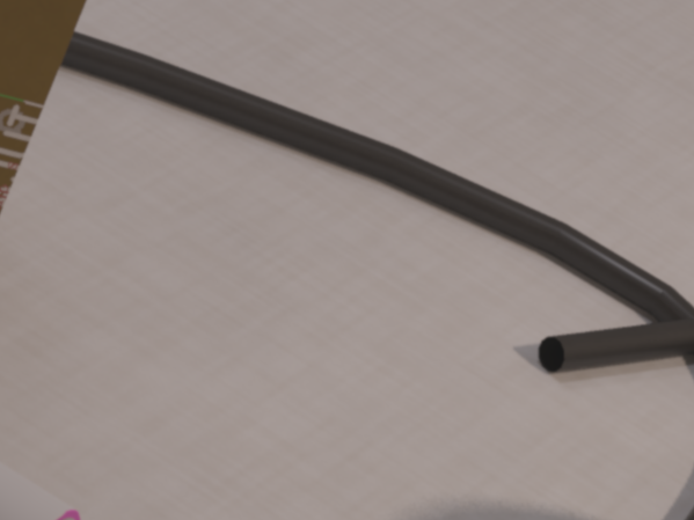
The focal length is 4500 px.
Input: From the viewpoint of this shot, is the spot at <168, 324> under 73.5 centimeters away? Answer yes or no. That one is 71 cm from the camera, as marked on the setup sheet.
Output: Yes
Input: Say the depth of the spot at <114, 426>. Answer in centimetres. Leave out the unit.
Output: 67.8
